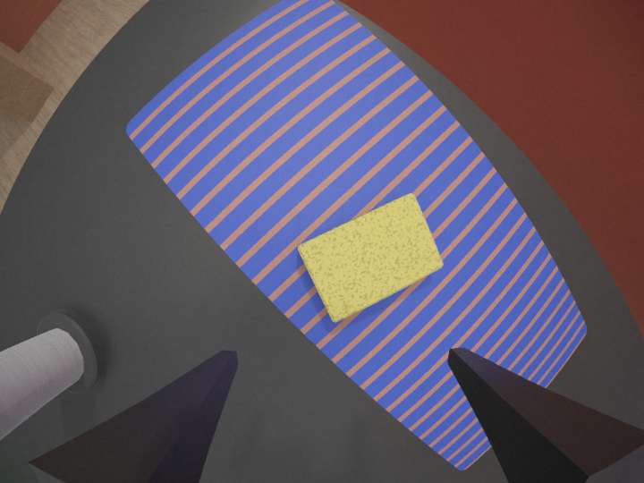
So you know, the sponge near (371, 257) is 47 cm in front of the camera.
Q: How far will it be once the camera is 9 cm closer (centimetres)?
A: That comes to 38 cm.
